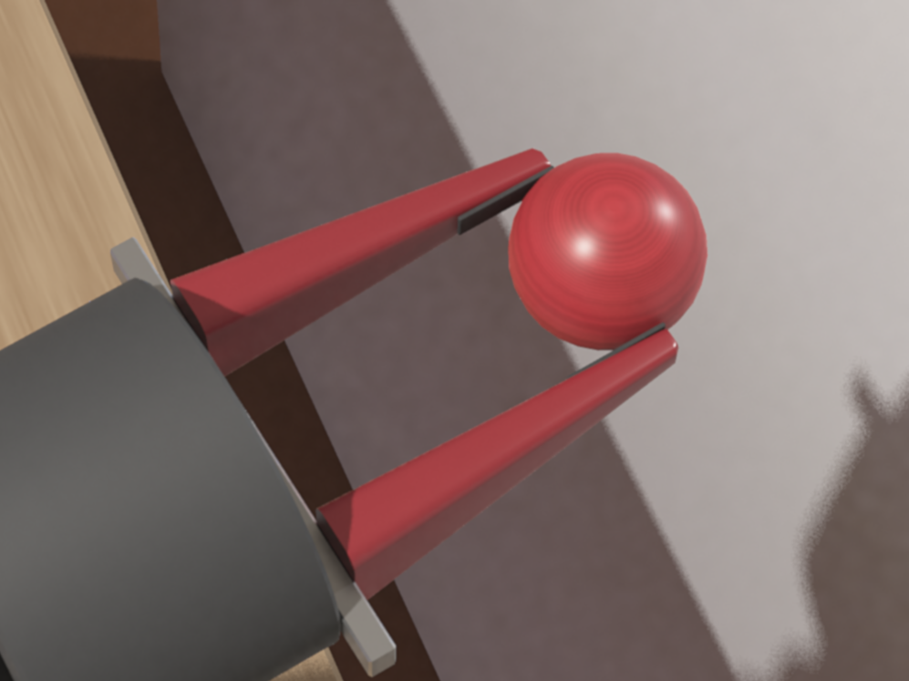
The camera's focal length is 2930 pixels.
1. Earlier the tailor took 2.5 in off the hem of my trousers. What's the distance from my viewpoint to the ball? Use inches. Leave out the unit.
22.4
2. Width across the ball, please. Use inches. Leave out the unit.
1.5
